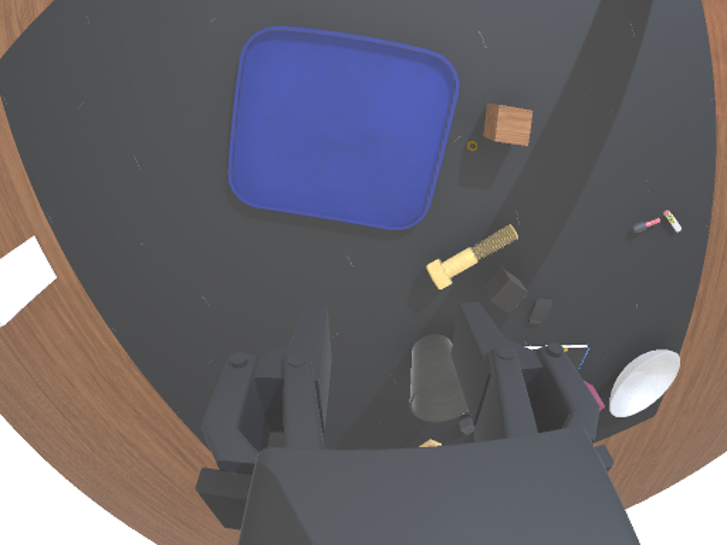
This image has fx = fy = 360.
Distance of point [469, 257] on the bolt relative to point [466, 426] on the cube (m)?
about 0.315 m

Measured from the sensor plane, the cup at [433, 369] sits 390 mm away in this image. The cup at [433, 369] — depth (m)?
0.39 m

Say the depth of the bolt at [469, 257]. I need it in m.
about 0.376 m

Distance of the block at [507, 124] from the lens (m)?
about 0.295 m

